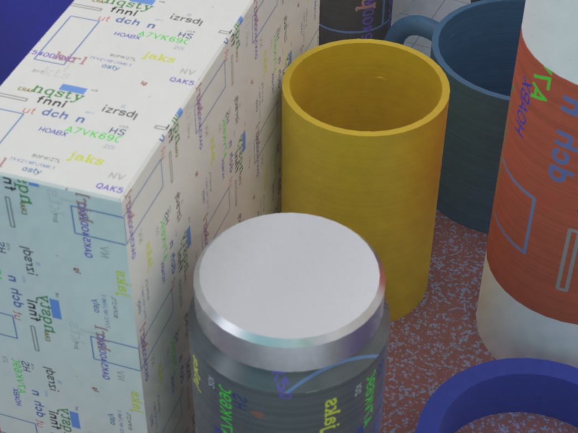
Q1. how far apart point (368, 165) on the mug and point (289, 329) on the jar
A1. 119 mm

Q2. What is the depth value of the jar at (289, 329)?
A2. 369 mm

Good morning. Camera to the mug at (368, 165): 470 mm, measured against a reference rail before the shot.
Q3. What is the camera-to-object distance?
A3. 470 mm

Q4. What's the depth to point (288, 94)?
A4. 481 mm

